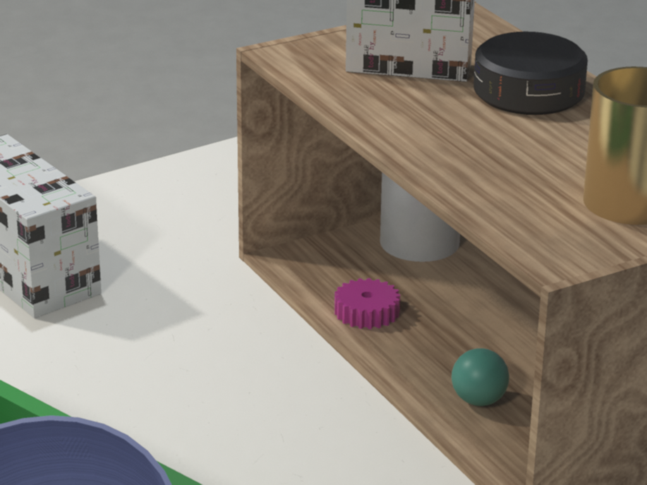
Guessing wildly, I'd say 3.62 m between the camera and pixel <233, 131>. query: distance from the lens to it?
Approximately 3.82 m

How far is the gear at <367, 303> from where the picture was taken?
Approximately 1.5 m

